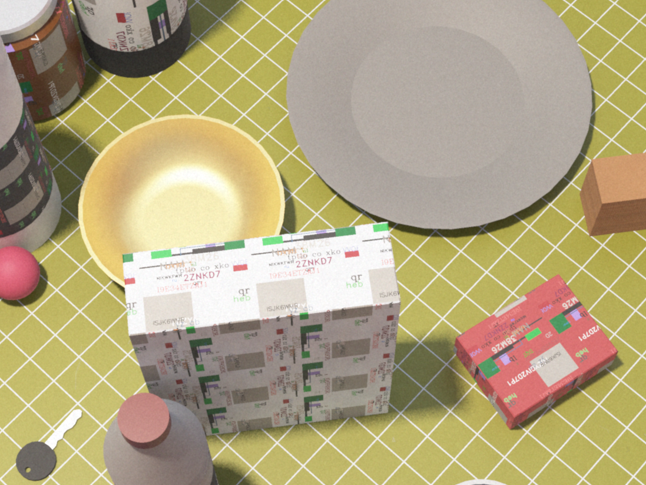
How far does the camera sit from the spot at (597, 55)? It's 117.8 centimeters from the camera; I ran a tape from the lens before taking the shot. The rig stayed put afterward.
117.8 centimeters
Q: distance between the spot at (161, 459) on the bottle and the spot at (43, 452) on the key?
about 20.5 centimeters
